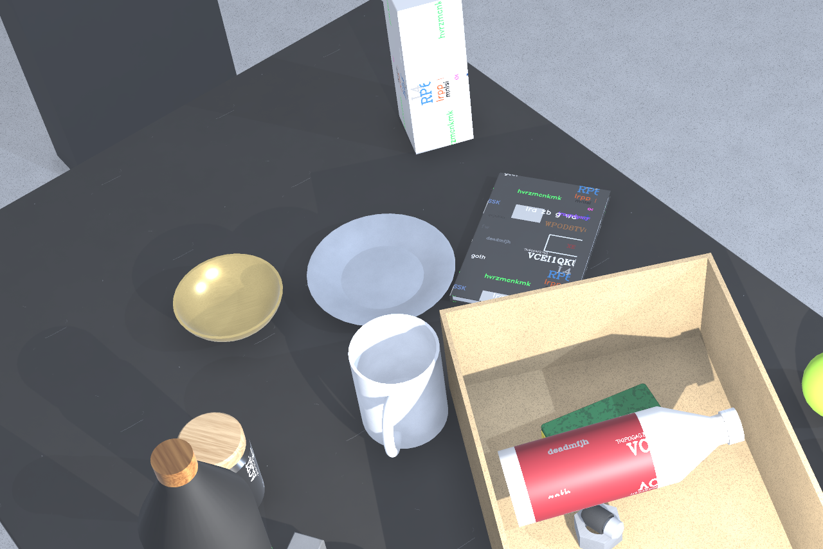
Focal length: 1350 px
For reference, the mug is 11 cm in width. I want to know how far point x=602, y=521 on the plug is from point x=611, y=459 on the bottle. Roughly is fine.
Approximately 9 cm
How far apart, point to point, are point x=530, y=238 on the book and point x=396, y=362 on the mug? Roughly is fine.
Approximately 30 cm
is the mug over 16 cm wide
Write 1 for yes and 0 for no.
0
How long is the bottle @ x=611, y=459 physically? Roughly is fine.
Approximately 28 cm
